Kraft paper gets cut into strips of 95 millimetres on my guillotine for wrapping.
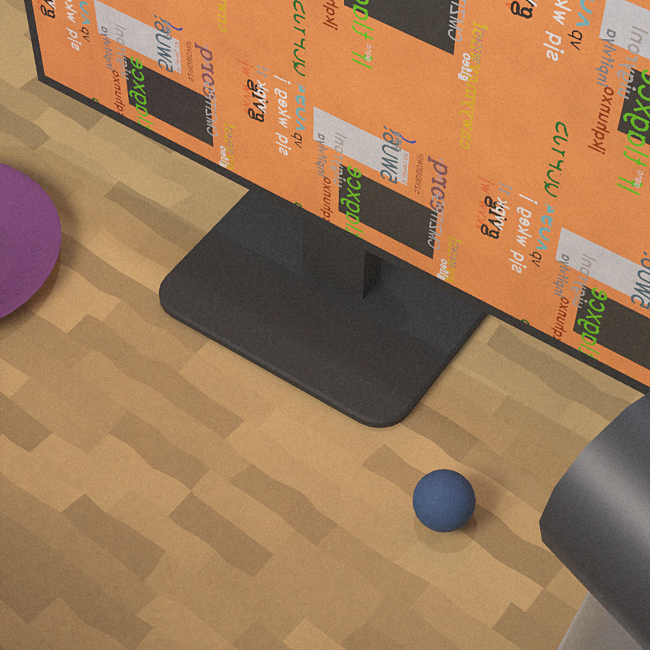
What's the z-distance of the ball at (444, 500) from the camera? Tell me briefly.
It's about 1051 millimetres away.
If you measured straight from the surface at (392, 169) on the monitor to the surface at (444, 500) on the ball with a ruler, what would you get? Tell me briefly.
About 223 millimetres apart.
